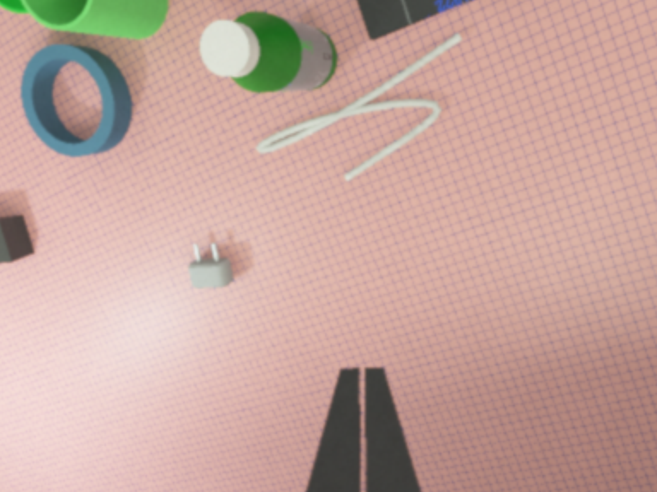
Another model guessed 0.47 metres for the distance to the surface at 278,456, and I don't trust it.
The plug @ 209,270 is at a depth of 0.46 metres.
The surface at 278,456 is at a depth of 0.54 metres.
